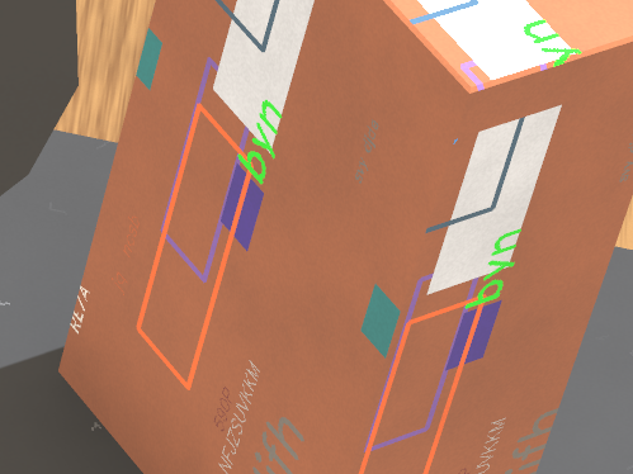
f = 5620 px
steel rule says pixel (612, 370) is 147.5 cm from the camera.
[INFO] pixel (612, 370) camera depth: 147.5 cm
